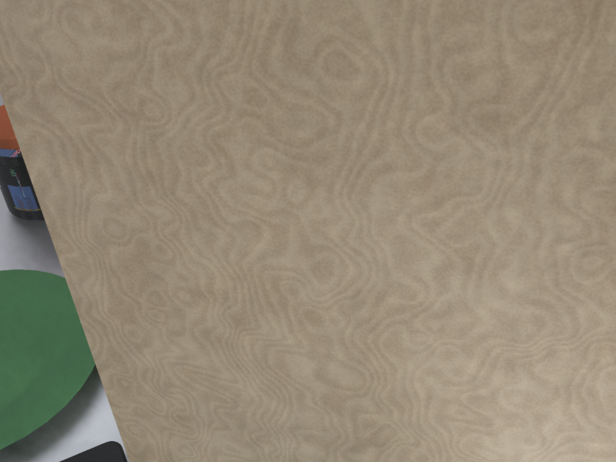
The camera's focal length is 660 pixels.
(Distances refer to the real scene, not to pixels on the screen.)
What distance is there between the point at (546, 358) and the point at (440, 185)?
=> 9.1 cm
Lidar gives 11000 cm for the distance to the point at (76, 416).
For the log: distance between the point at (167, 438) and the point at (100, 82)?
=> 23.7 cm
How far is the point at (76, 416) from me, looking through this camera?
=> I think there's been a mix-up: it looks like 51.2 cm, not 11000 cm.
